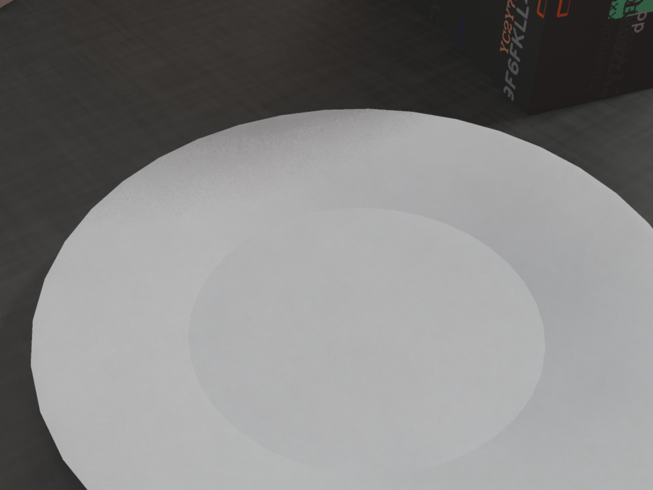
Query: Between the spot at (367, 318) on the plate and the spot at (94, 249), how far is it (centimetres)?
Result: 7.5 centimeters
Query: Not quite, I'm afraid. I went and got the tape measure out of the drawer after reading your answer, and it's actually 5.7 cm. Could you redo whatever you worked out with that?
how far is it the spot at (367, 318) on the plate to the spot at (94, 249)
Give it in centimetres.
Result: 5.7 centimeters
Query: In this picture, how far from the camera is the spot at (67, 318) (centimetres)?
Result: 15.7 centimeters
